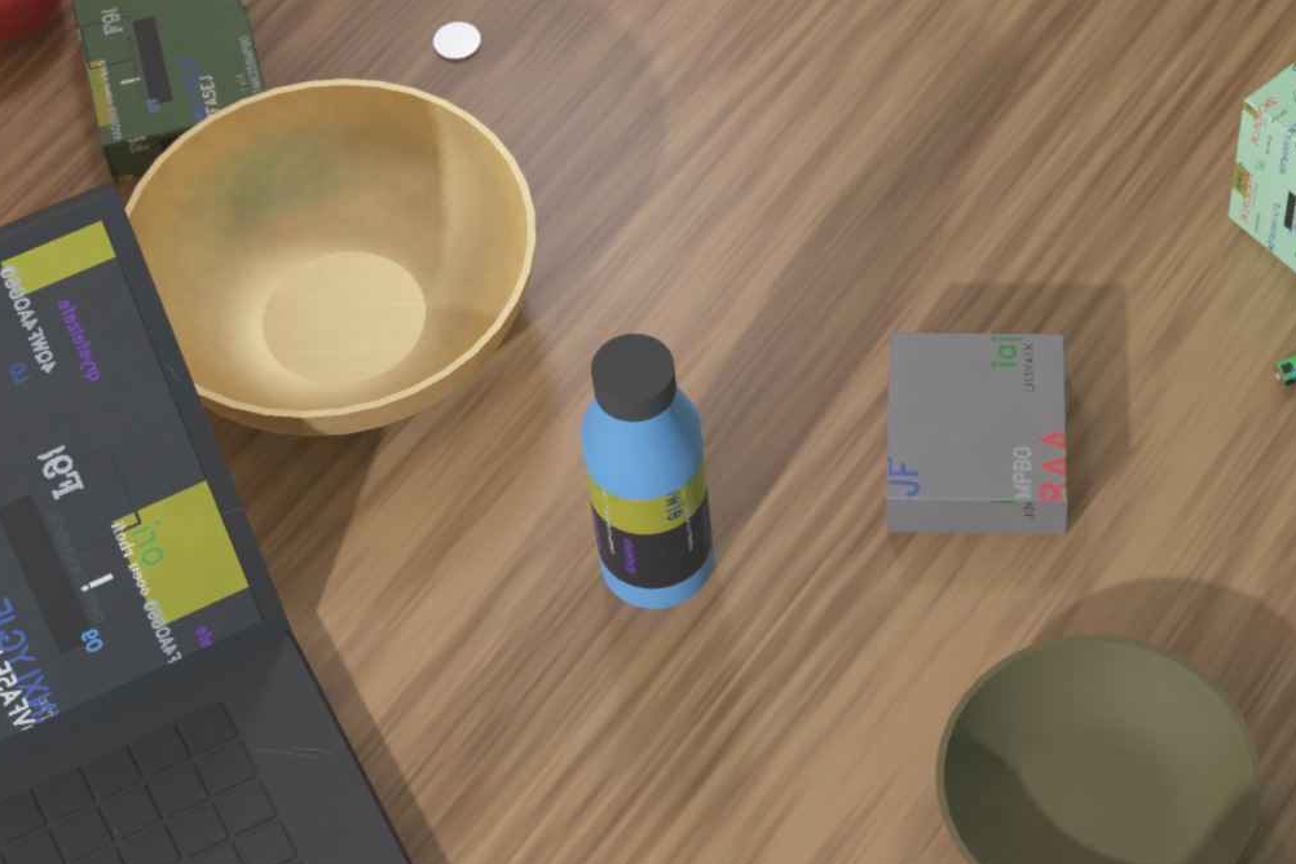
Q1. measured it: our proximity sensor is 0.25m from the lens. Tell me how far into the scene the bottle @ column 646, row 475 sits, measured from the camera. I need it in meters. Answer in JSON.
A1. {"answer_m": 1.176}

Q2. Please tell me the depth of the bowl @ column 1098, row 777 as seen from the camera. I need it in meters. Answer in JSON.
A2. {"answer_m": 1.208}

